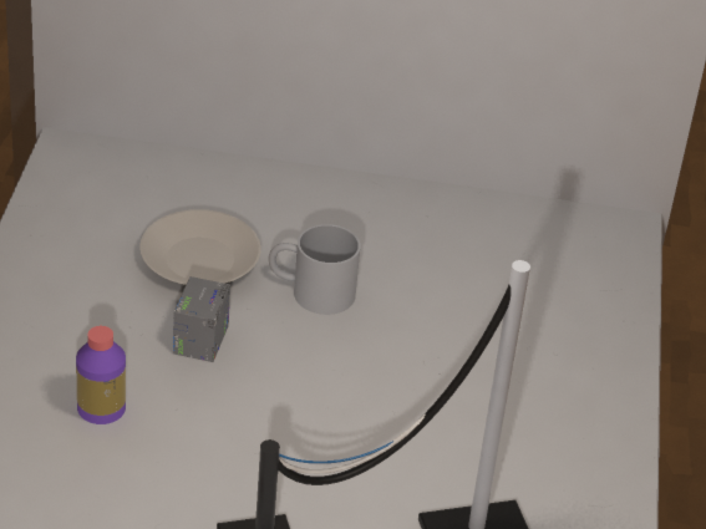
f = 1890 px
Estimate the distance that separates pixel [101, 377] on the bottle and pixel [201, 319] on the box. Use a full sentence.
Measured point to point, pixel [101, 377] on the bottle and pixel [201, 319] on the box are 17 centimetres apart.
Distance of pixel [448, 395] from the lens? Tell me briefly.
The depth of pixel [448, 395] is 200 centimetres.
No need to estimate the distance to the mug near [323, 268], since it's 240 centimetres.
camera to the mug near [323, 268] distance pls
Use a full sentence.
The camera is separated from the mug near [323, 268] by 240 centimetres.
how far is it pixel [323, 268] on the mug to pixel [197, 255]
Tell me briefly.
Pixel [323, 268] on the mug and pixel [197, 255] are 21 centimetres apart.
